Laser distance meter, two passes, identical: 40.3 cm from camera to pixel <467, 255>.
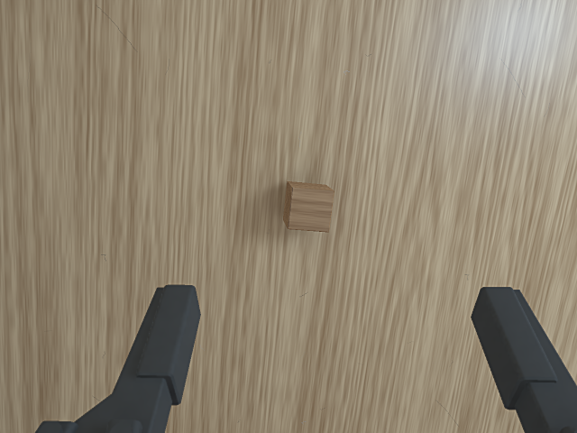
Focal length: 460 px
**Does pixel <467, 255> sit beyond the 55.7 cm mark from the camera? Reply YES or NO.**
NO.

